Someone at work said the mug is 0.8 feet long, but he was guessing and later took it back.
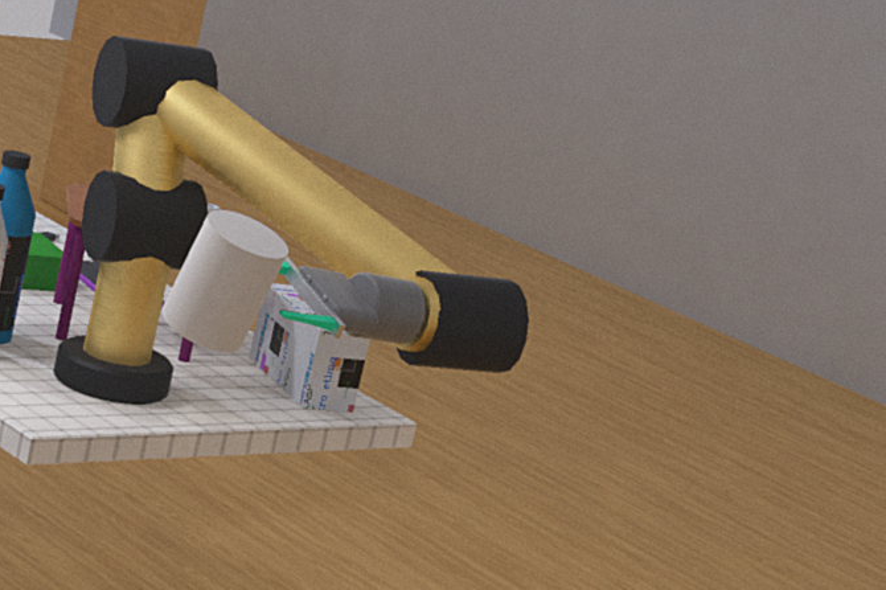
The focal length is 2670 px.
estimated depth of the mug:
8 feet
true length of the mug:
0.4 feet
